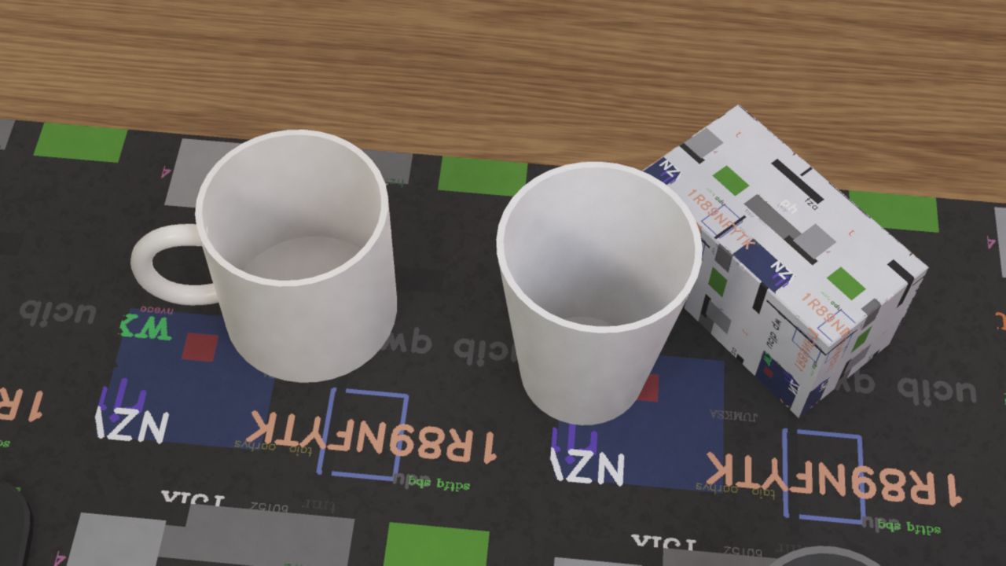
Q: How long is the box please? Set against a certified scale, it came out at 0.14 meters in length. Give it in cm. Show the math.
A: Actual span = 14.0 cm (your figure)
There's nothing to calculate: the length is 14.0 cm.
